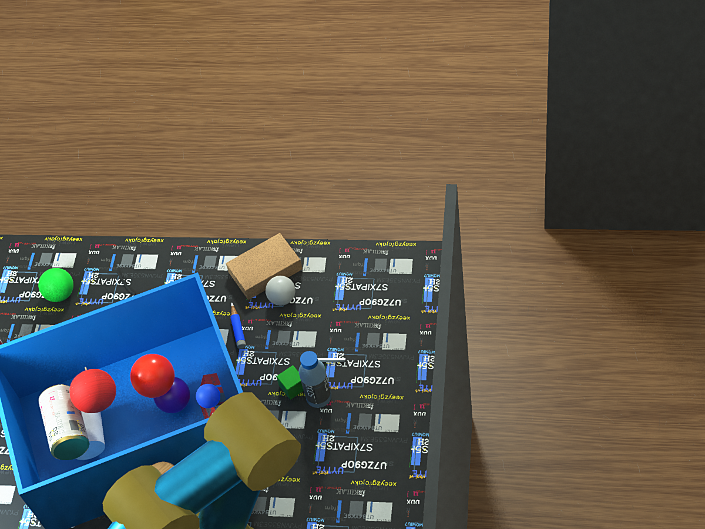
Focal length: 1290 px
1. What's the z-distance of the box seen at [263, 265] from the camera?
Approximately 249 cm.
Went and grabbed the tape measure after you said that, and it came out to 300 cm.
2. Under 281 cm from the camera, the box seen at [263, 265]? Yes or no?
No.
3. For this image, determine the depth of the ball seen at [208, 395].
Approximately 270 cm.
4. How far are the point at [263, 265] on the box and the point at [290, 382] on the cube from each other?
Approximately 33 cm.
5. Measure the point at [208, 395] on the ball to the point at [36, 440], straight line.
Approximately 43 cm.
